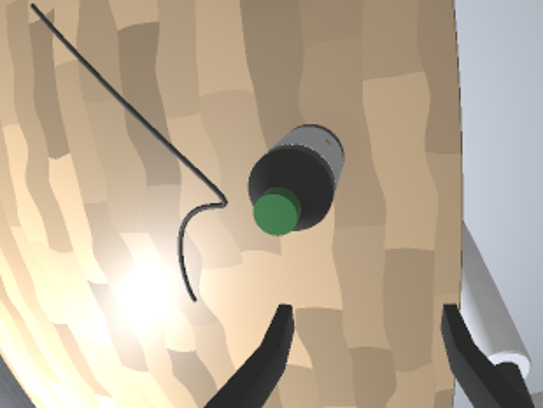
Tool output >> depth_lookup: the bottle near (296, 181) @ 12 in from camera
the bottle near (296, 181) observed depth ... 12 in
